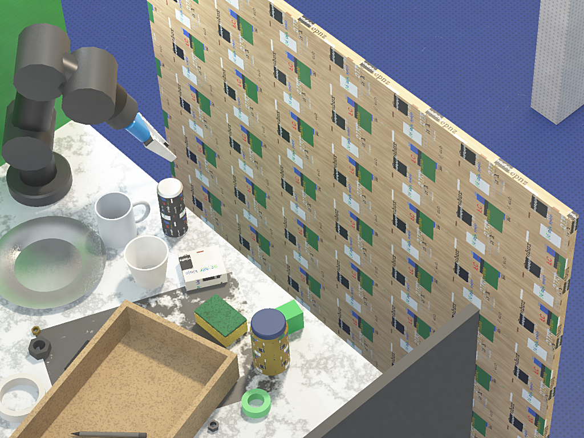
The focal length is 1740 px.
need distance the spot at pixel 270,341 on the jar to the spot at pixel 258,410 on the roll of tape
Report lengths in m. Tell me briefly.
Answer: approx 0.13 meters
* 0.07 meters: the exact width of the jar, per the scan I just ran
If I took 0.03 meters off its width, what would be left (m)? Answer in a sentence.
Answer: That comes to 0.04 meters.
